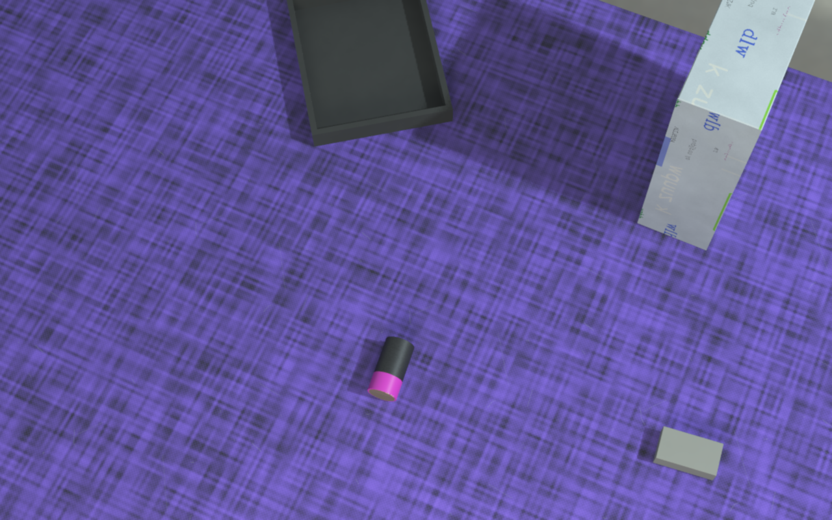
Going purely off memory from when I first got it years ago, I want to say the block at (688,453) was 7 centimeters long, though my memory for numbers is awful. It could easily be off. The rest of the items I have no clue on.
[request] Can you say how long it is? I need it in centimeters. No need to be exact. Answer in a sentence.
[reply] The longest visible dimension of the block at (688,453) is 5 centimeters.
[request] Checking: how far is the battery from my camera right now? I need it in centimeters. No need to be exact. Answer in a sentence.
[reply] The depth at the battery is 104 centimeters.
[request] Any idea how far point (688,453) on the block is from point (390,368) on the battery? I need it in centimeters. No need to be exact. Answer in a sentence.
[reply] The direct distance between point (688,453) on the block and point (390,368) on the battery works out to 26 centimeters.
